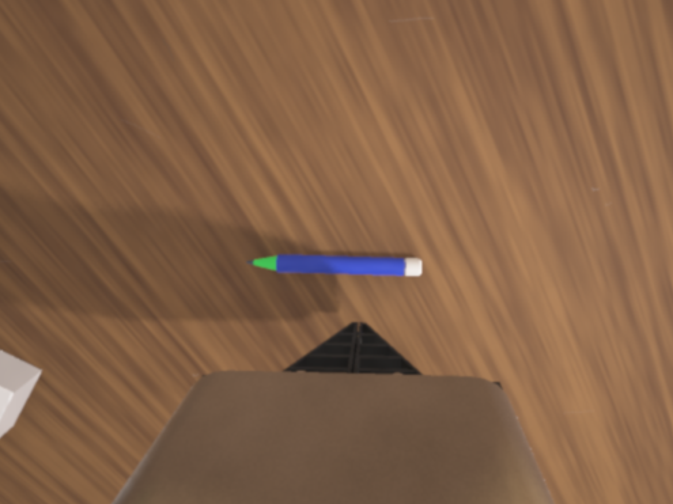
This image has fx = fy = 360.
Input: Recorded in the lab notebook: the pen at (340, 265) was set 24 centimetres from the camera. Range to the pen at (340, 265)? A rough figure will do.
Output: 24 centimetres
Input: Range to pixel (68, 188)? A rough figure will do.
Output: 25 centimetres
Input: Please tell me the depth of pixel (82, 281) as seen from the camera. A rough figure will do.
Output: 28 centimetres
